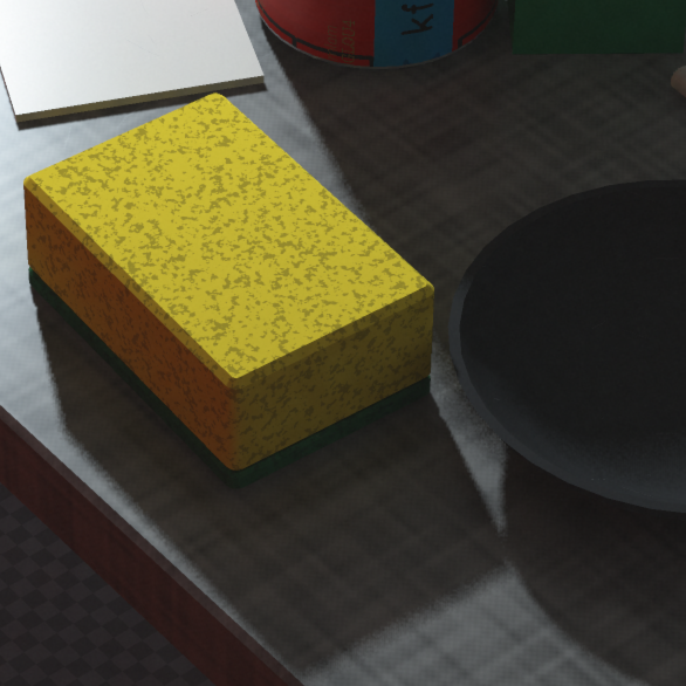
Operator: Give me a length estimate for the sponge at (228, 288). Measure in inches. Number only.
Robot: 4.3
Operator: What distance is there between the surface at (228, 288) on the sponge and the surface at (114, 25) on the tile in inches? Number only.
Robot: 6.5
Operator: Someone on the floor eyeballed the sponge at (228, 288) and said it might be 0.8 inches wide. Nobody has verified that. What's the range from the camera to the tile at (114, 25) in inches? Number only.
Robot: 43
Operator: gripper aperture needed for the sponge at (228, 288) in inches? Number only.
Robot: 3
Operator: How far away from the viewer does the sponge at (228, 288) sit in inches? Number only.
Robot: 37.4
